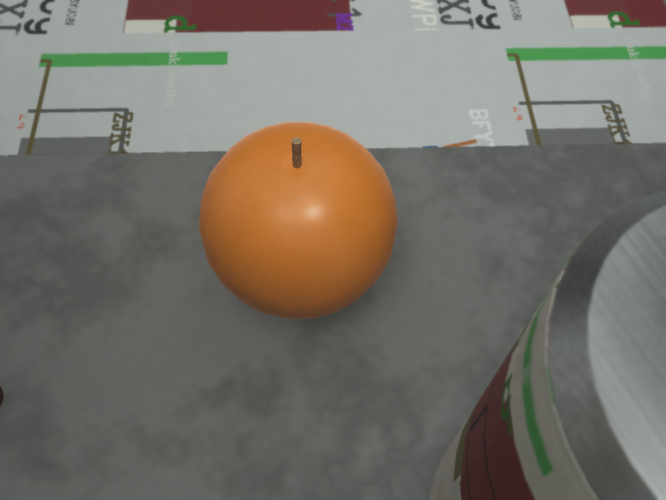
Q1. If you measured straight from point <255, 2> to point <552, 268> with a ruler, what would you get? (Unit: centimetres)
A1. 17.2 cm

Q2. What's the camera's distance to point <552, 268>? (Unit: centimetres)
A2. 23.7 cm

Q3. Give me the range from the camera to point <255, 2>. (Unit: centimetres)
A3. 30.2 cm

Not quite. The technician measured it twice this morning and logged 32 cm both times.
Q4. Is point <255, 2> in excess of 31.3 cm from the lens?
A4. yes

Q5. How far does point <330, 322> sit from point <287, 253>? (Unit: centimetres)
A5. 5.1 cm

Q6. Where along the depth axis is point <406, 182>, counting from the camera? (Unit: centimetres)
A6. 26.9 cm

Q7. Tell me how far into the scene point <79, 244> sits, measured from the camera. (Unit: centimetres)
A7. 25.1 cm

